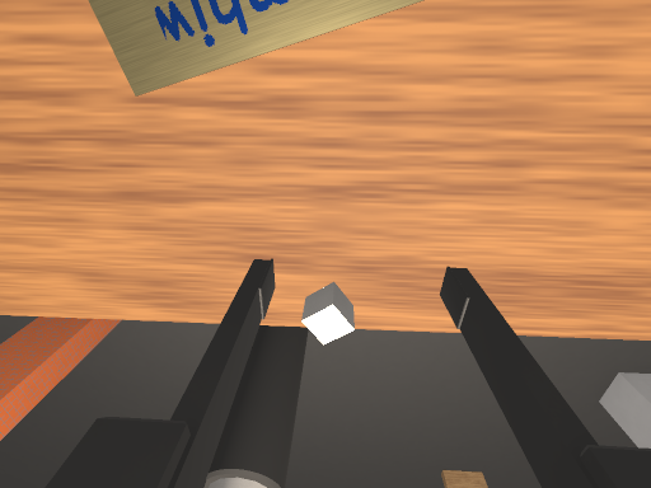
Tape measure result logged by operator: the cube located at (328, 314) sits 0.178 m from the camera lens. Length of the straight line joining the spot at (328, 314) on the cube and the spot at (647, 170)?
0.193 m
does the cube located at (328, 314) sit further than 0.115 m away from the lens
yes
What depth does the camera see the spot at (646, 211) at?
0.163 m
